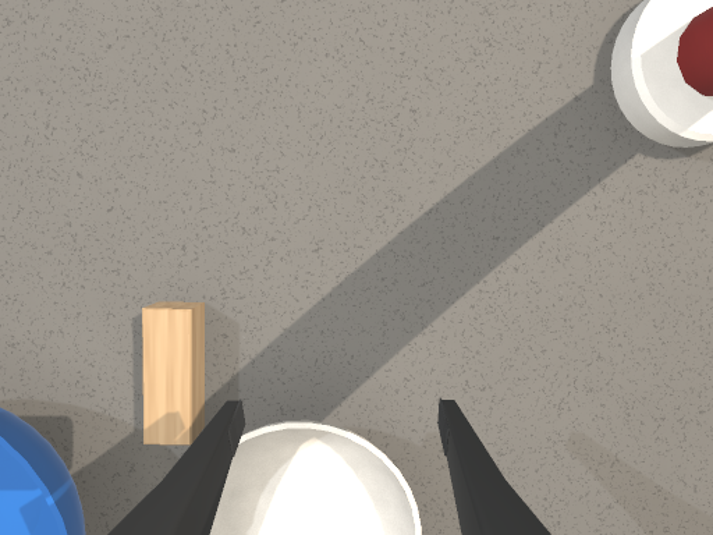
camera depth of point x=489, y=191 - 24 cm
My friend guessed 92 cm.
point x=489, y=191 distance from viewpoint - 24 cm
